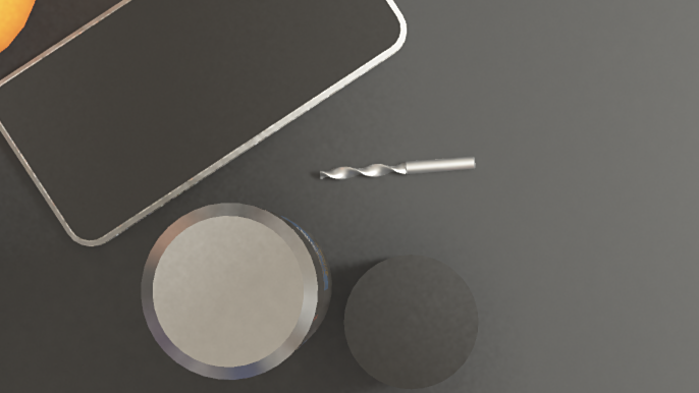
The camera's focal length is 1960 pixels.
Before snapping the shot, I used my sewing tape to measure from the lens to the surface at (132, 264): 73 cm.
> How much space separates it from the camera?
73 cm
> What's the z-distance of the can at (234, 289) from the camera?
59.2 cm
